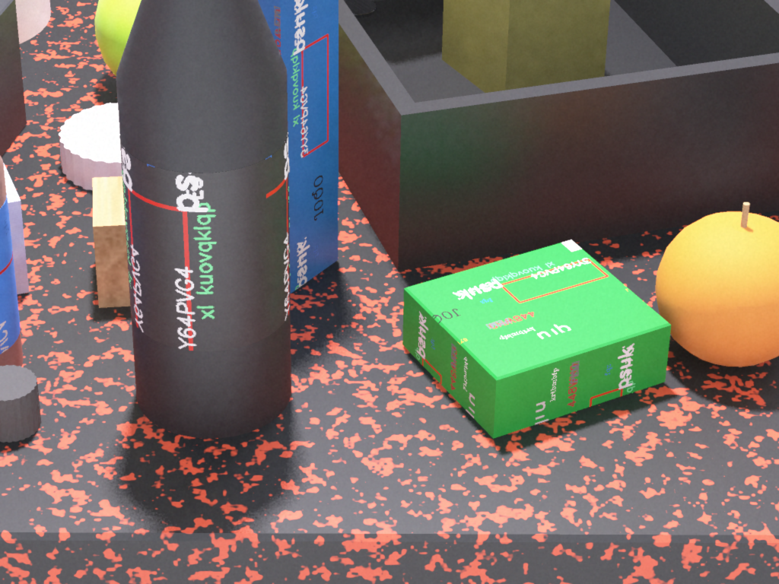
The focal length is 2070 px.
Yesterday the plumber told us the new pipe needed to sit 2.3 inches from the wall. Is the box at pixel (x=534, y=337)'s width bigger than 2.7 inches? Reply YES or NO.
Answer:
YES
